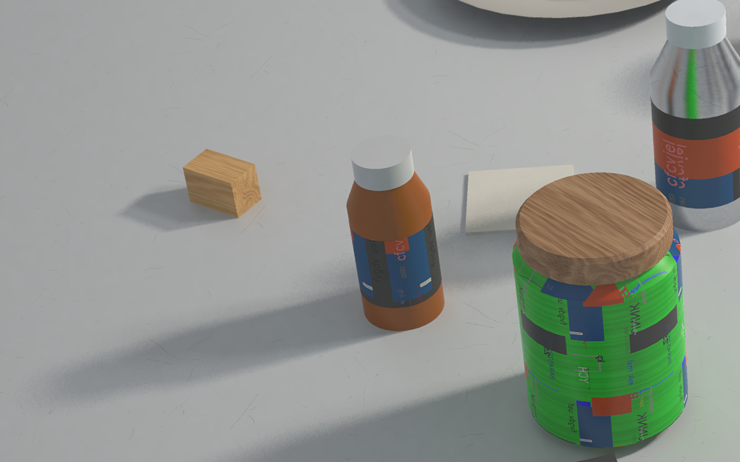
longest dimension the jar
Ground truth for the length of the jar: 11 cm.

11 cm

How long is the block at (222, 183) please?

4 cm

